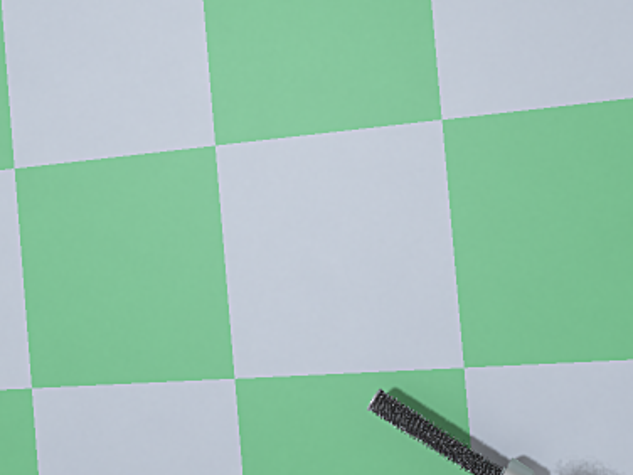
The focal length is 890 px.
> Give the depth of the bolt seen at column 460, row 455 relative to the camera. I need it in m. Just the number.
0.196
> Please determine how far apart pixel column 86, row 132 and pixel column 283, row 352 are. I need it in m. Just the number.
0.076
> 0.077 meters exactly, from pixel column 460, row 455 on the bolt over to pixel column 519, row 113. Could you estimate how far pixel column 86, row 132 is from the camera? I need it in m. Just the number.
0.233
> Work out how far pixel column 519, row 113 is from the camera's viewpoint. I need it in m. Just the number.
0.195
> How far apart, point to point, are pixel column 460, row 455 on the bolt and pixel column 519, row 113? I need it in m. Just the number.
0.077
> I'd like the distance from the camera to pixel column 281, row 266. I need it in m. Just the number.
0.216
